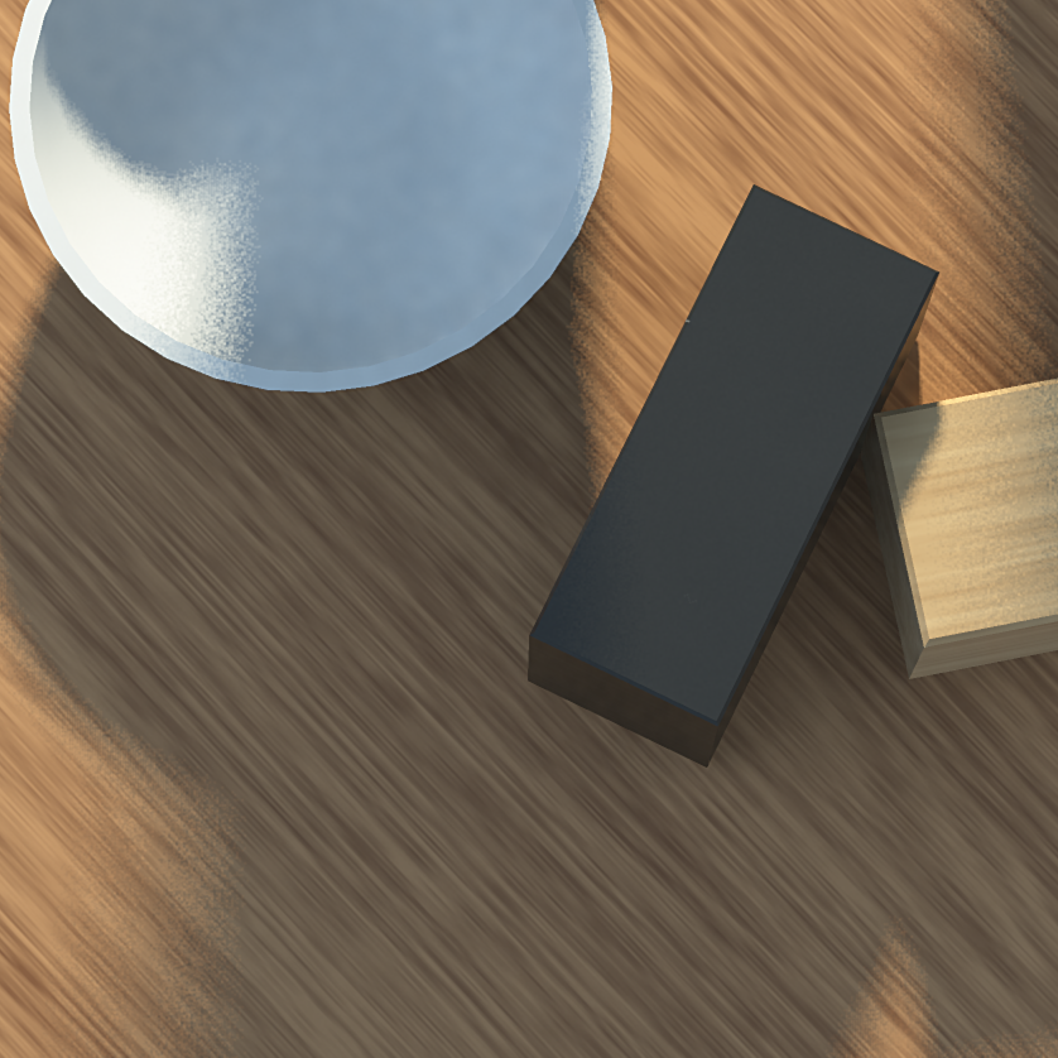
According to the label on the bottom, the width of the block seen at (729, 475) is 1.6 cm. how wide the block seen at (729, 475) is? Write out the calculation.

Physical size = 1.6 cm (given)
No estimate is needed, so the answer is 1.6 cm.
